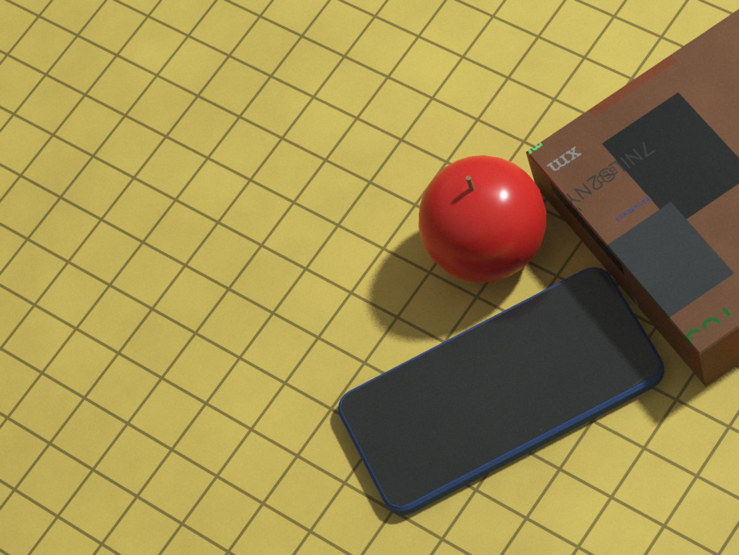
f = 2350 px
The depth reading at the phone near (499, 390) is 111.4 centimeters.
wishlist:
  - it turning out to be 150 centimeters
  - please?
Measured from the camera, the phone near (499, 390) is 111.4 centimeters away.
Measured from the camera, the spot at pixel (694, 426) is 109.3 centimeters away.
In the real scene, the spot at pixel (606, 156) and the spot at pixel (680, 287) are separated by 8.1 centimeters, point to point.
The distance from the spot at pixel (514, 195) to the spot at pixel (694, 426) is 13.8 centimeters.
